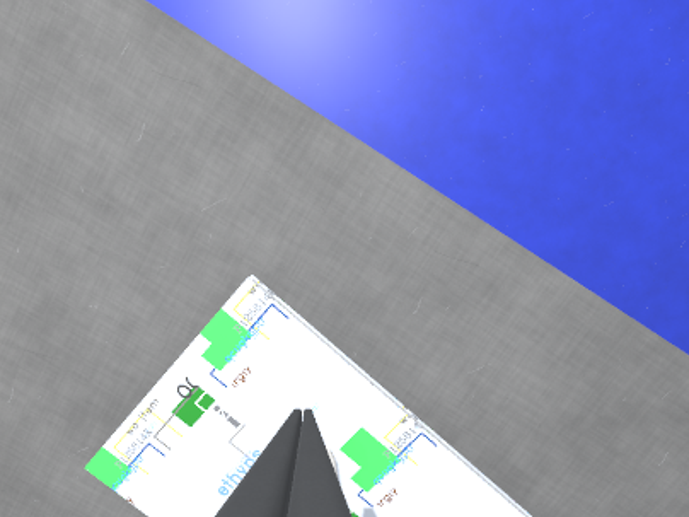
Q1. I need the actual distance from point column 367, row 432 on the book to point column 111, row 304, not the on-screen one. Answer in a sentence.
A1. The Euclidean distance from point column 367, row 432 on the book to point column 111, row 304 measures 0.17 m.

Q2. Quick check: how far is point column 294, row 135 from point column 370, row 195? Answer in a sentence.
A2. In the real scene, point column 294, row 135 and point column 370, row 195 are separated by 0.053 m, point to point.

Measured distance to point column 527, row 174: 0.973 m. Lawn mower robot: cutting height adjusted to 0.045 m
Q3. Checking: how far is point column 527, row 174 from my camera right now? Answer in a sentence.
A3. Seen from the camera, point column 527, row 174 lies at a depth of 0.973 m.

